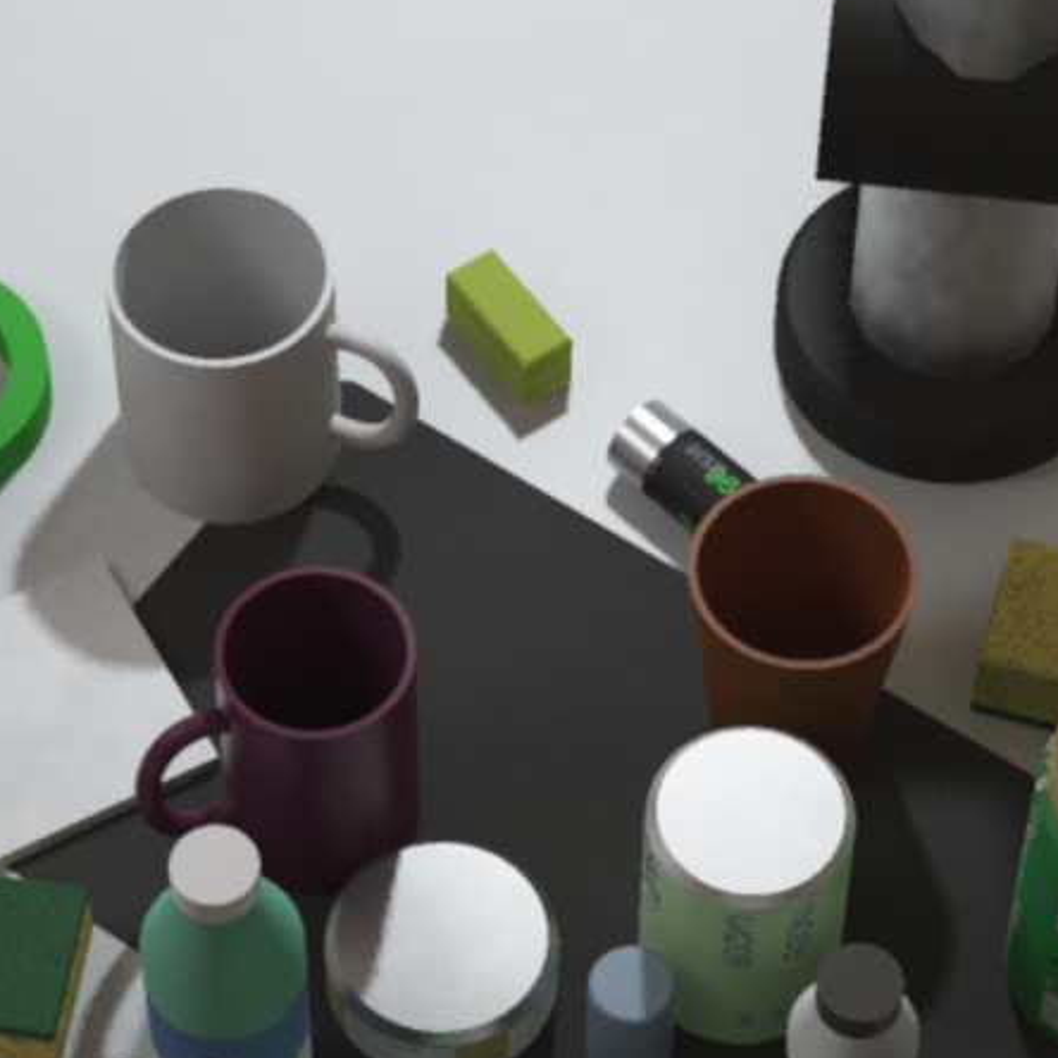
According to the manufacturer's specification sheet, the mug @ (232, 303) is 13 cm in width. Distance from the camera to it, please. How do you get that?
True size = 13.0 cm (your figure)
Endpoints: (120, 415), (334, 286)
Size in pixels = √((334 − 120)² + (415 − 286)²) = 250 px
Focal length ≈ 4670 px
Distance from the camera = focal length × true size / size in pixels = 4670 × 13.0 / 250 = 242.8 cm
